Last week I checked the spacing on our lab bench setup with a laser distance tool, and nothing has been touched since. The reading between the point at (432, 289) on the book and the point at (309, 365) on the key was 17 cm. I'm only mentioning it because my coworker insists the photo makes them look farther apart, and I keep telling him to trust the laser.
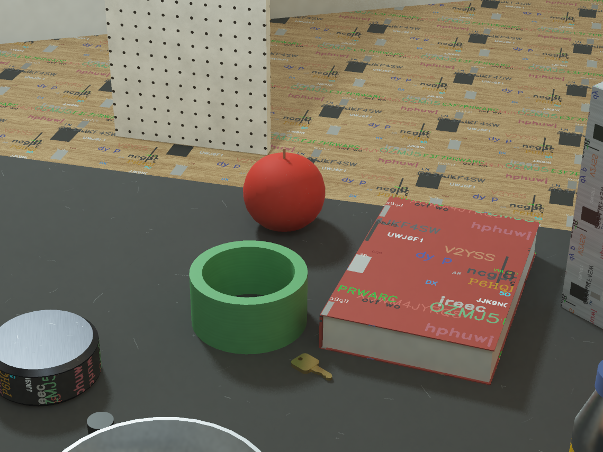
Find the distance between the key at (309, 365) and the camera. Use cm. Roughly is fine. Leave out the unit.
129

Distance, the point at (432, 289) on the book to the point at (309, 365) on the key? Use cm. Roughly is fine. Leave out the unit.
17

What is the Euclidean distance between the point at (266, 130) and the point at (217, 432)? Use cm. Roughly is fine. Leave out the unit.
333

